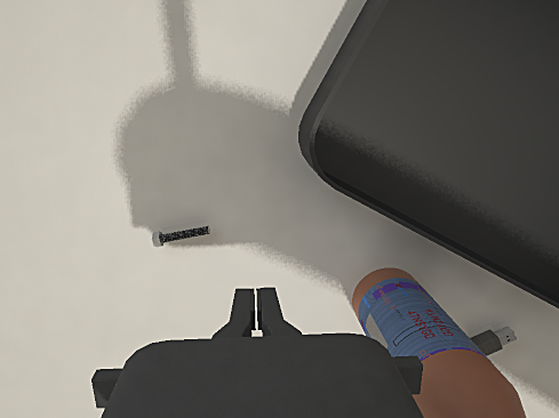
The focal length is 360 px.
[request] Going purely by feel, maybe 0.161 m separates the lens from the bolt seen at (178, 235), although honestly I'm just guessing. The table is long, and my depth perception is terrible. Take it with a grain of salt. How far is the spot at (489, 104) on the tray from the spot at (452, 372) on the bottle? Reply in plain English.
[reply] approx 0.161 m
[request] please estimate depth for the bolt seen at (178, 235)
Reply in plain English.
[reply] About 0.238 m from the camera.
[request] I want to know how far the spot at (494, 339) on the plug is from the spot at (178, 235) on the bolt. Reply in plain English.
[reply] They're about 0.237 m apart.
